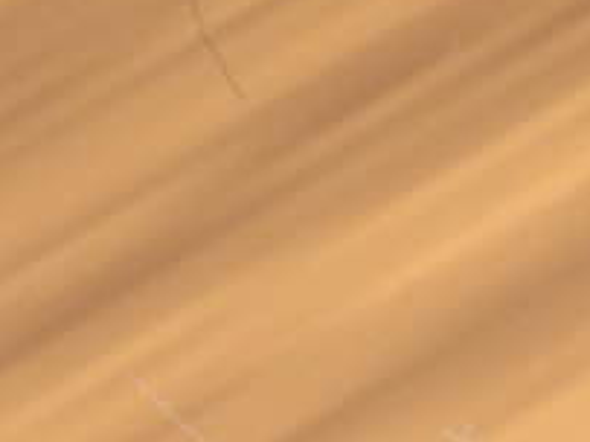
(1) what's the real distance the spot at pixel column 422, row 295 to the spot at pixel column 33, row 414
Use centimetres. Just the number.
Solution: 3.9
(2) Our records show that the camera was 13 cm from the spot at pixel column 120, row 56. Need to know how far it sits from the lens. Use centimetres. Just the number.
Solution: 13
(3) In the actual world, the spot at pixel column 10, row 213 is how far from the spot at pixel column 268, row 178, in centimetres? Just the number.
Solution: 2.7
